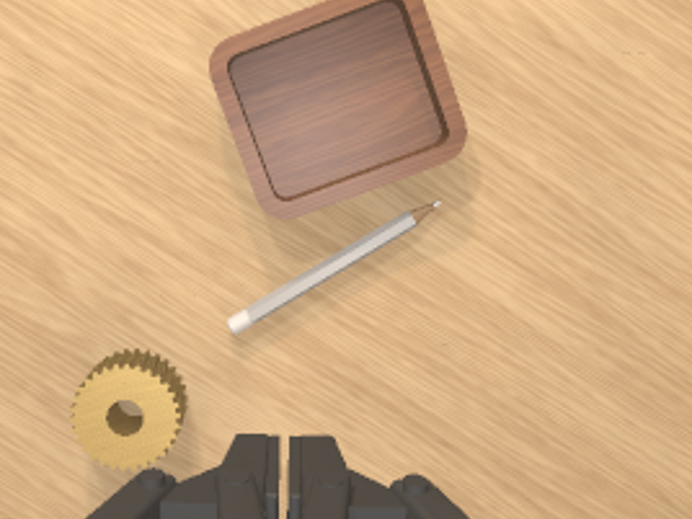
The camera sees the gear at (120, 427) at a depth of 35.6 cm.
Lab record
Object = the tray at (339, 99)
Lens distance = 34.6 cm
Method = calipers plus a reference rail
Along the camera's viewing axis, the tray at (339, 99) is 34.6 cm out.
